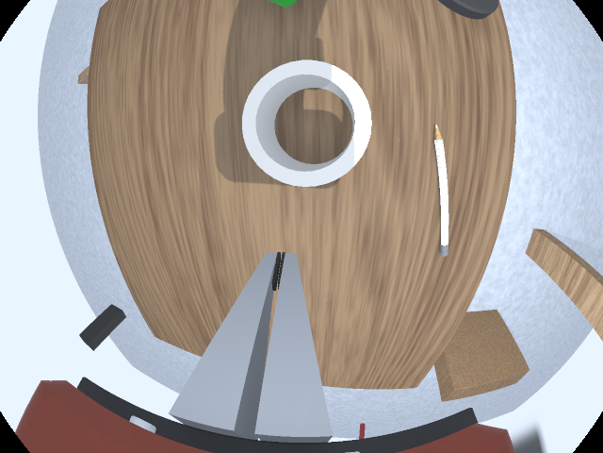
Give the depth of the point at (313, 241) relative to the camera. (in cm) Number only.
24

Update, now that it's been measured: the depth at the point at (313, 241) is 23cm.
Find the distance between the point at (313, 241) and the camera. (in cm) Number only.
23

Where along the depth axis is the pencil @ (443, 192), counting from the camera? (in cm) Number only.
17

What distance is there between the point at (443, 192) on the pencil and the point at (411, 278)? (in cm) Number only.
10

